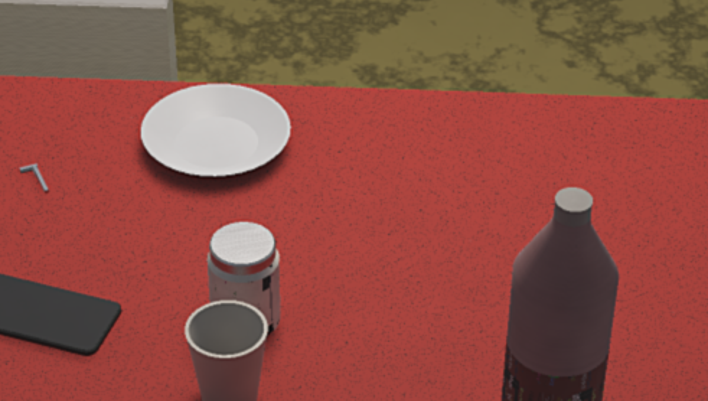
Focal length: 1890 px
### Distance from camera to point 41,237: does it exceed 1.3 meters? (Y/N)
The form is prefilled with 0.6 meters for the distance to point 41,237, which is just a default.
Y

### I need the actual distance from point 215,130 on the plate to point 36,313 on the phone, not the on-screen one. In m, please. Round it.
Around 0.3 meters

